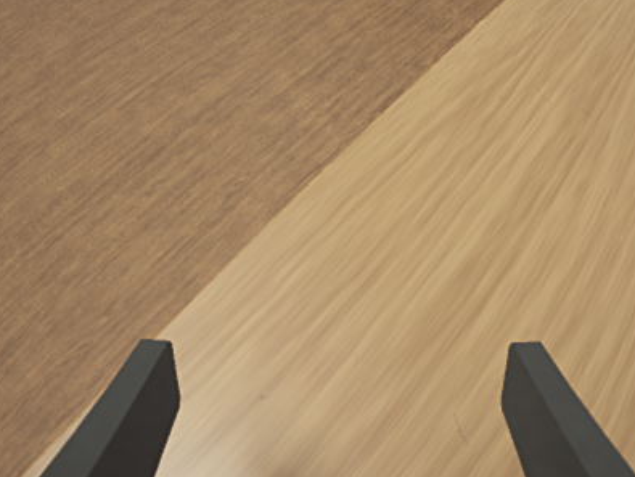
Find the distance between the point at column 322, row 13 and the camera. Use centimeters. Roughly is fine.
Estimated at 181cm.
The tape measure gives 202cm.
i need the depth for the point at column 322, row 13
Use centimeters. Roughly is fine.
You said it's 202cm.
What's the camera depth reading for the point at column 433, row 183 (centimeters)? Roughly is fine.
It's 22cm away.
